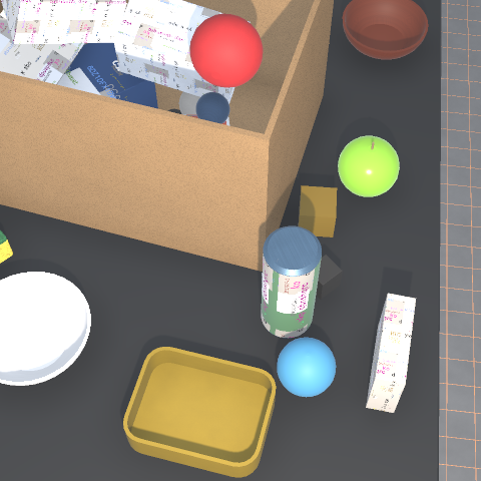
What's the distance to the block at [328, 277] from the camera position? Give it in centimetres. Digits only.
86.1
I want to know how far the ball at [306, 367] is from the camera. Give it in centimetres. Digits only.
78.3
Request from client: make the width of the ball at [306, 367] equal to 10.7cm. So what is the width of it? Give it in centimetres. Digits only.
5.5
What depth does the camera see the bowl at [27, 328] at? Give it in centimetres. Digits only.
84.8
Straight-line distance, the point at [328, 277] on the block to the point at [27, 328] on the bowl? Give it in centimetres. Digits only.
30.7
